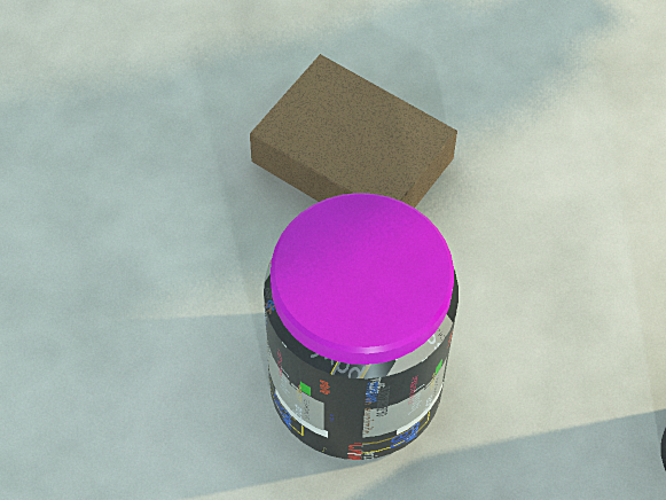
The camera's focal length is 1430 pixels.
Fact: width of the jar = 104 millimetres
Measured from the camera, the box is 969 millimetres away.
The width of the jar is 104 millimetres.
